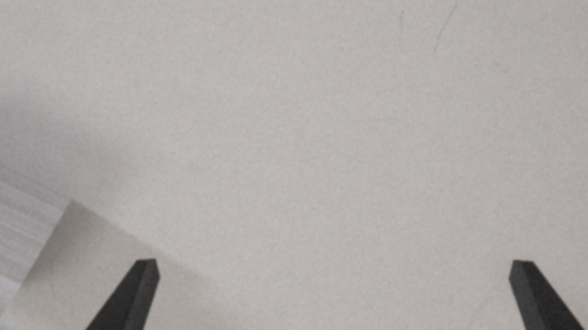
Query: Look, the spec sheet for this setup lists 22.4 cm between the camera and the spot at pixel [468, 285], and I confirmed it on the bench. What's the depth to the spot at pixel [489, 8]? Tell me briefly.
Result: The depth is 15.8 cm.
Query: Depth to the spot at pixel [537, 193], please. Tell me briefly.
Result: That's 19.5 cm.
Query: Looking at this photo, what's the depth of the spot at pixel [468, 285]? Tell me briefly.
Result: According to the information above, 22.4 cm.
